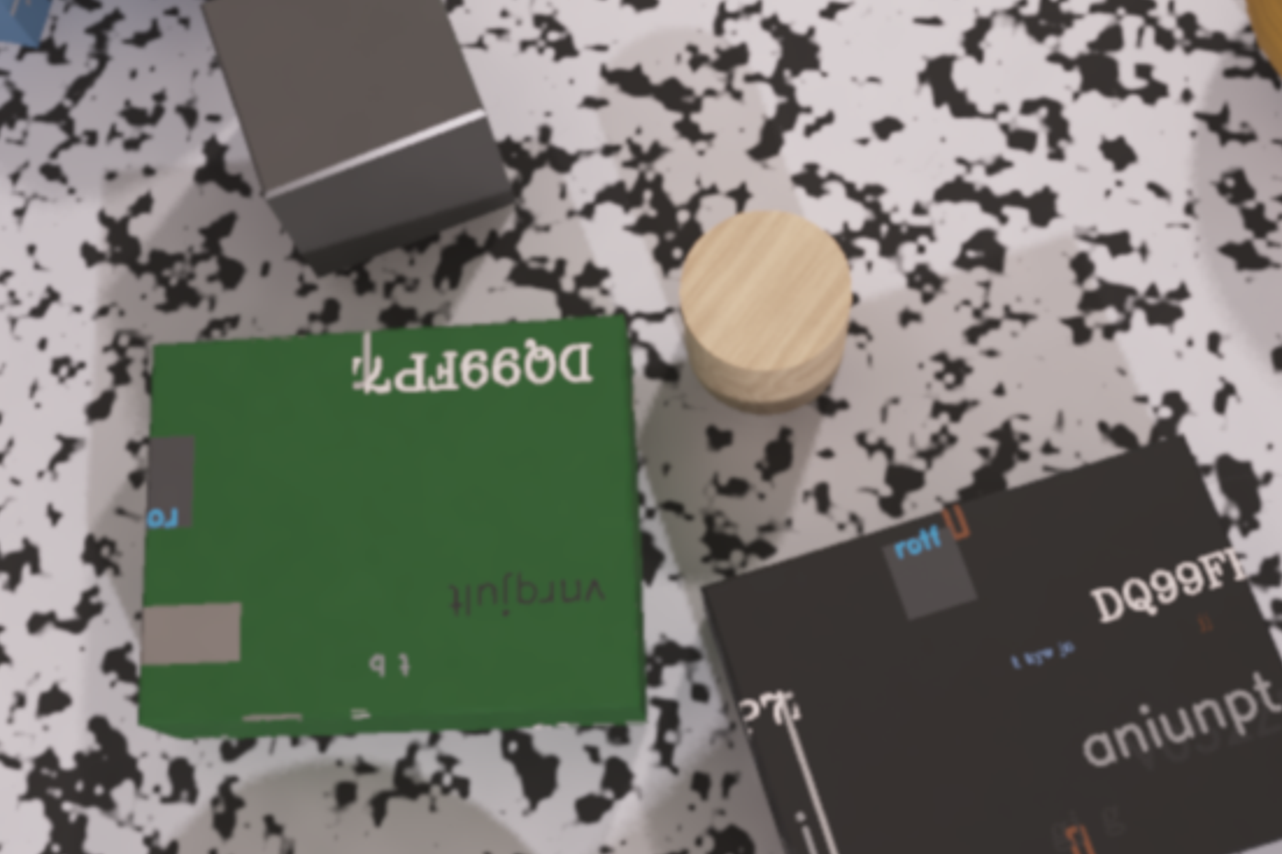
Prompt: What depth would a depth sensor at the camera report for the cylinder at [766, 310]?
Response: Around 322 mm.

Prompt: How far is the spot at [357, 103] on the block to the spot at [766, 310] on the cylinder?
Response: Around 83 mm.

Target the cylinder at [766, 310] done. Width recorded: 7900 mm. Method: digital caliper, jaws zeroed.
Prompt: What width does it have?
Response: It looks closer to 29 mm, so I'd double-check that 7900 mm.

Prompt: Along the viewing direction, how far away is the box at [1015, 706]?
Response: Around 297 mm.

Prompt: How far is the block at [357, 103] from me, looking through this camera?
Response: Around 329 mm.

